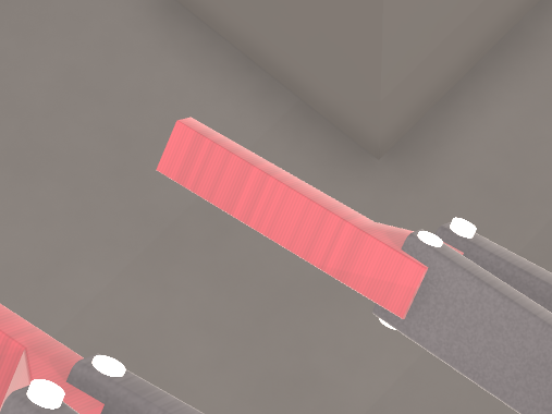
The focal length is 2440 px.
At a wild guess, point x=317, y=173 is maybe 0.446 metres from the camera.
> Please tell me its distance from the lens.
1.59 metres
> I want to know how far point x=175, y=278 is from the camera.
1.558 metres
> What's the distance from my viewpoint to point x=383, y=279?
0.414 metres
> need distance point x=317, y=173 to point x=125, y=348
0.172 metres
